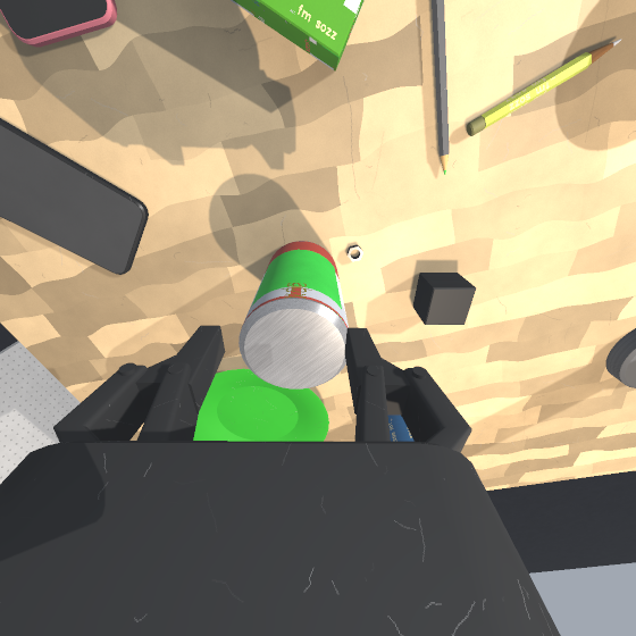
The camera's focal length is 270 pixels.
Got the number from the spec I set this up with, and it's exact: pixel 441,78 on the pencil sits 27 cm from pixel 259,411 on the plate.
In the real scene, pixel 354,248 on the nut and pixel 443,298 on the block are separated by 7 cm, point to point.
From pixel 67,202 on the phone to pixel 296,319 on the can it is 17 cm.
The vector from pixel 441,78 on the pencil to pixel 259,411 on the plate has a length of 27 cm.
